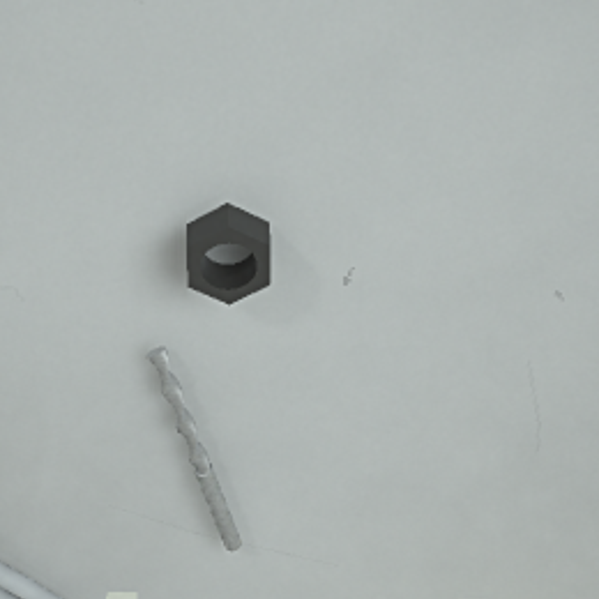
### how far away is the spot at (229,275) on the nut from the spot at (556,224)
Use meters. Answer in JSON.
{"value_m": 0.064}

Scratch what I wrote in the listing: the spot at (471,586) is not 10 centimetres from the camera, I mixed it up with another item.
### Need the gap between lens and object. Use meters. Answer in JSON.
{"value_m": 0.26}

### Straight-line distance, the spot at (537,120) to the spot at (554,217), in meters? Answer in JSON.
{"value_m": 0.022}

